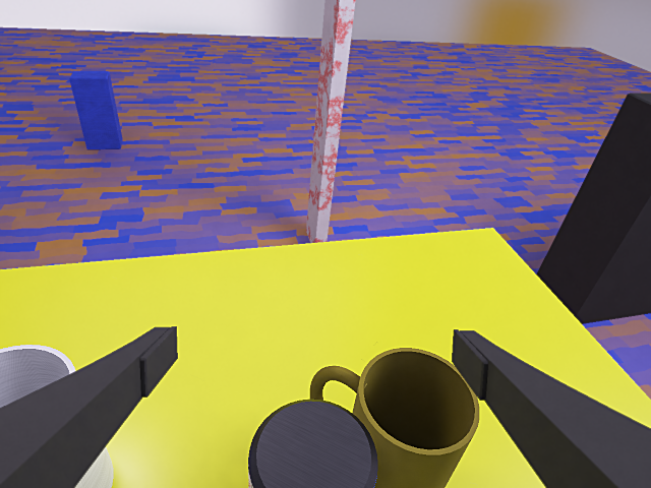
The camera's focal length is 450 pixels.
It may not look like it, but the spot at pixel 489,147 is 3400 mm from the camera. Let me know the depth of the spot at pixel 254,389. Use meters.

That's 0.49m.

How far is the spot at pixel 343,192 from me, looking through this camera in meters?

2.679m from the camera.

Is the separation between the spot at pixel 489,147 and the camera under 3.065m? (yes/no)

No

